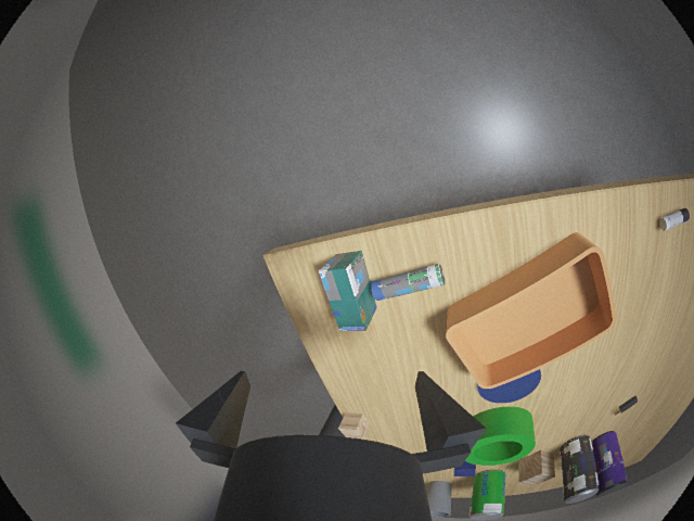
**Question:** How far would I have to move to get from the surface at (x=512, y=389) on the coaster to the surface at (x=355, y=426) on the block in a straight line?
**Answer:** About 249 millimetres

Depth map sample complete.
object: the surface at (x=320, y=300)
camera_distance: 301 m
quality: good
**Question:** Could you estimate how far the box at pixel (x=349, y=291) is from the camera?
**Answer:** About 227 millimetres

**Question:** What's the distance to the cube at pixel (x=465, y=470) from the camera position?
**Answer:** About 305 millimetres

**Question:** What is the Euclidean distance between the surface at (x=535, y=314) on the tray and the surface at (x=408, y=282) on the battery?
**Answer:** About 143 millimetres

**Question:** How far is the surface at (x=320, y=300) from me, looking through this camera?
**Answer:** It looks closer to 301 millimetres, so I'd double-check that 301 m.

